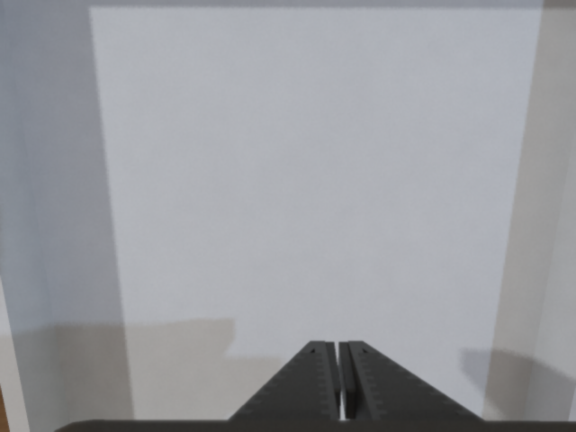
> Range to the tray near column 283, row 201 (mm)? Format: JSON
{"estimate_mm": 172}
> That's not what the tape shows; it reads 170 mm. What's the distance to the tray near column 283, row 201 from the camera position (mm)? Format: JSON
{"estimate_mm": 170}
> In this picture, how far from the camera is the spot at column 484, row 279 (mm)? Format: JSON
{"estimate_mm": 179}
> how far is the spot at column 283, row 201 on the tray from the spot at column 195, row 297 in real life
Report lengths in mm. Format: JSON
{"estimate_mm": 49}
